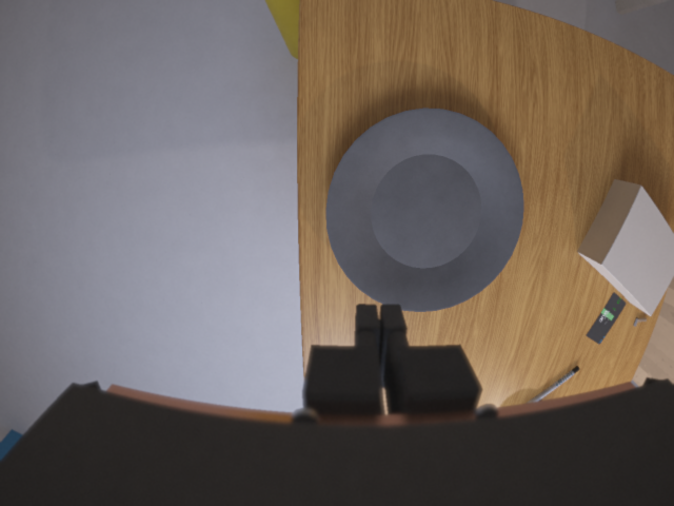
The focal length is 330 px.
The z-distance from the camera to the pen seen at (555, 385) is 0.45m.
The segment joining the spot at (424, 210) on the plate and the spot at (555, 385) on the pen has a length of 0.39m.
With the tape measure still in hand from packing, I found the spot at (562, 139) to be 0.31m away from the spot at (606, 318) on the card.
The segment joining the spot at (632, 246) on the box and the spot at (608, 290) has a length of 0.11m.
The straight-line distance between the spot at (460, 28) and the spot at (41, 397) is 2.52m.
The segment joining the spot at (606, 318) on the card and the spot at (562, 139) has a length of 0.31m.
